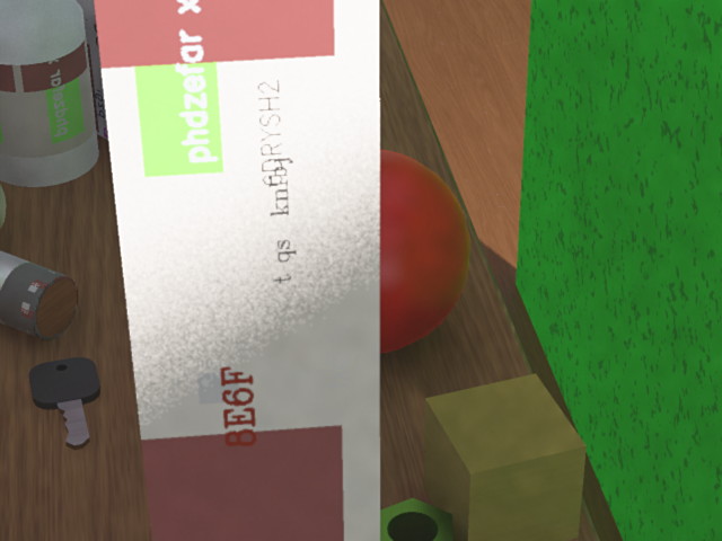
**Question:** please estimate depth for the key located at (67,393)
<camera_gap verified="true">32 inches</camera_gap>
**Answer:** 32 inches.

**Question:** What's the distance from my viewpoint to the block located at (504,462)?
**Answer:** ~27.4 inches.

